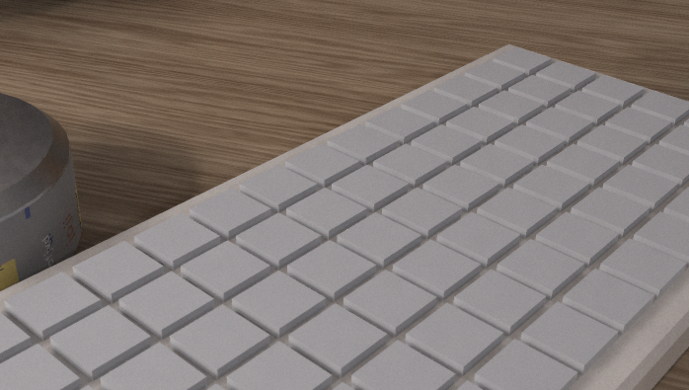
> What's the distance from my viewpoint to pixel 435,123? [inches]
11.9
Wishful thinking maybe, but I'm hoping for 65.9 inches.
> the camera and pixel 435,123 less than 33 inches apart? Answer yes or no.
yes
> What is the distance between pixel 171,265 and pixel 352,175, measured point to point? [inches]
2.6
